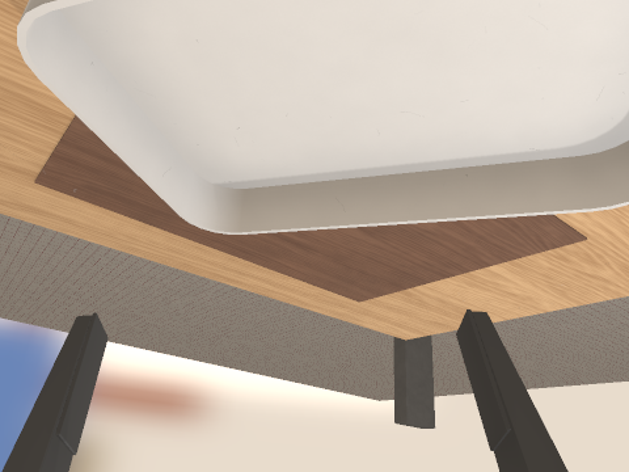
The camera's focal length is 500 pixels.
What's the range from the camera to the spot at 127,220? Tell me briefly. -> The depth is 405 mm.
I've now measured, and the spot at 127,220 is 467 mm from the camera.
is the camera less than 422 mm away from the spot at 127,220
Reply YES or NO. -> NO
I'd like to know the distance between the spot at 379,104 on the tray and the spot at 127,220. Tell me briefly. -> It comes to 285 mm.
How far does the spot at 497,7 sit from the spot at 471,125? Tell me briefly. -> 84 mm
